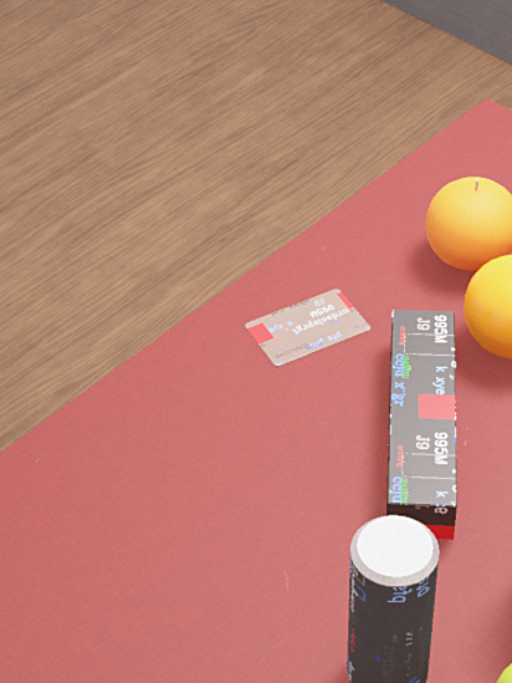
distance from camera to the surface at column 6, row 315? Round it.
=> ~249 cm
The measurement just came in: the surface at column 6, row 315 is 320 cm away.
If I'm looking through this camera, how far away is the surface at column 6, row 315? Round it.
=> 320 cm
